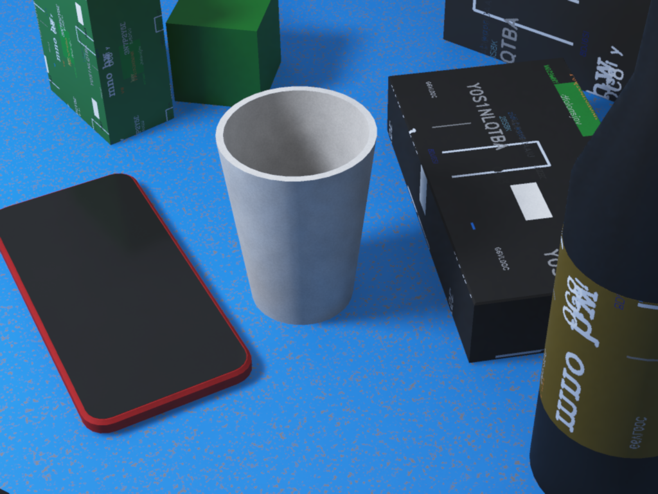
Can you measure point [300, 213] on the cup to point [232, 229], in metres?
The distance is about 0.108 m.

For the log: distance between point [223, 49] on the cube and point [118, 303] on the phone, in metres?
Around 0.17 m, point to point.

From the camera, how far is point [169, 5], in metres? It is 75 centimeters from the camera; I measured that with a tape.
It's 0.75 m.

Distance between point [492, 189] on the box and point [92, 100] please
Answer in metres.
I get 0.22 m.

